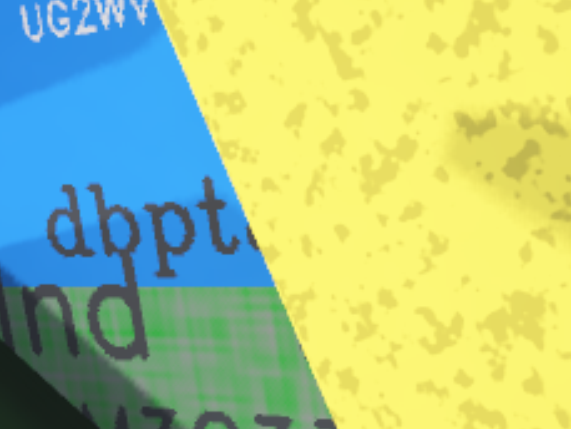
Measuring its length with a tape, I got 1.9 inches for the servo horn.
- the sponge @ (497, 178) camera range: 6.7 inches.
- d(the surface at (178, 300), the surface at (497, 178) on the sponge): 3.4 inches.
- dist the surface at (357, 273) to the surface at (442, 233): 0.6 inches.
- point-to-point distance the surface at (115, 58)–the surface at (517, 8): 3.7 inches.
